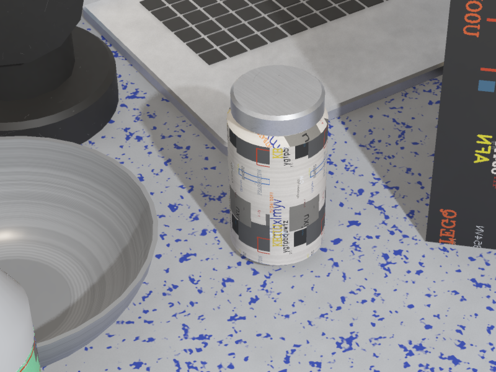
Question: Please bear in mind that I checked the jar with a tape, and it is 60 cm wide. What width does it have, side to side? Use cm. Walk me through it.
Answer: 60 cm can't be right, so I'll go by the picture.
Depth: about 75.8 cm
Opposite edges: (228, 165), (326, 165)
Size in pixels = 326 - 228 = 98 px
Focal length: about 1240 px
Real size = depth * size in pixels / focal length = 75.8 * 98 / 1240 = 6.0 cm
